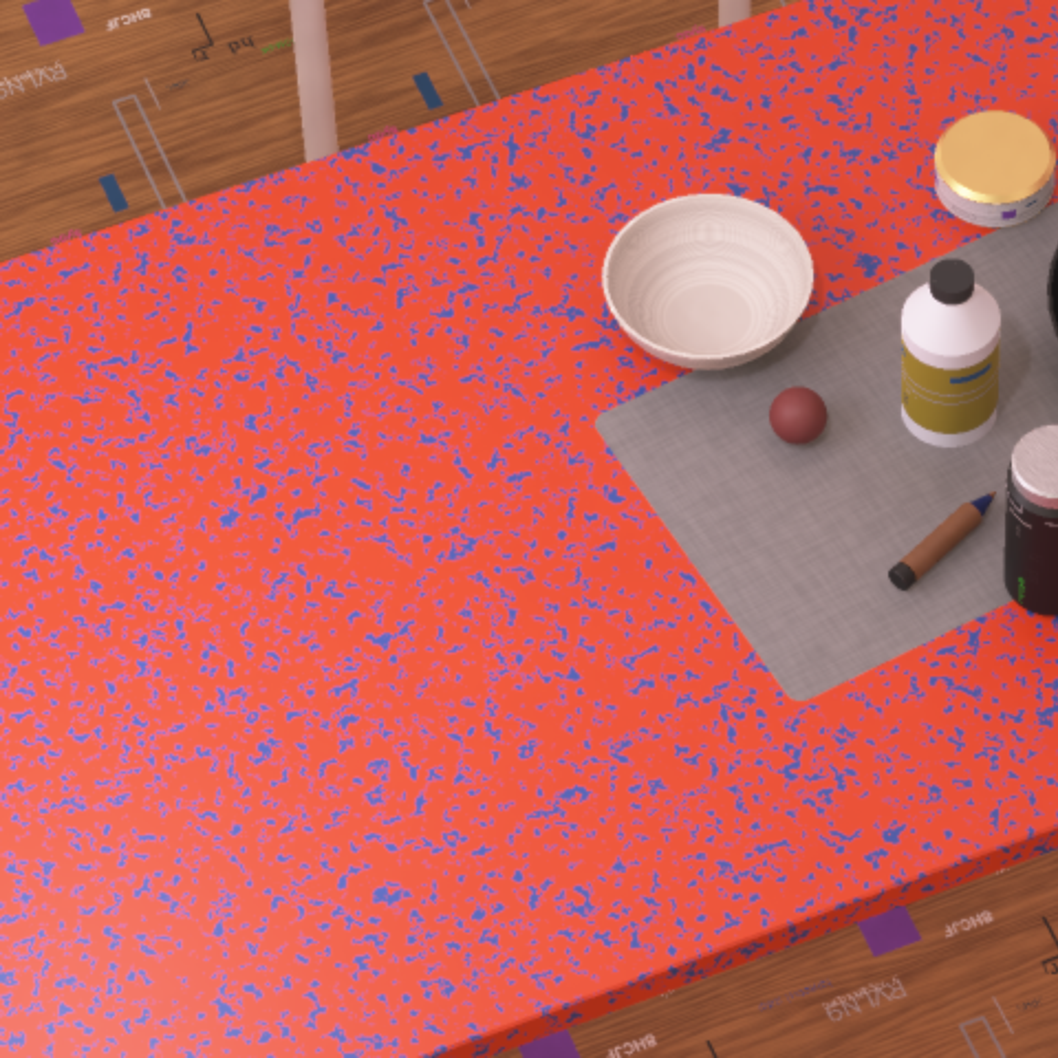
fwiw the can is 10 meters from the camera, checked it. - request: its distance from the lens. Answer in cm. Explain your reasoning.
Depth ≈ 1000.0 cm (as stated)
Answer: 1000.0 cm
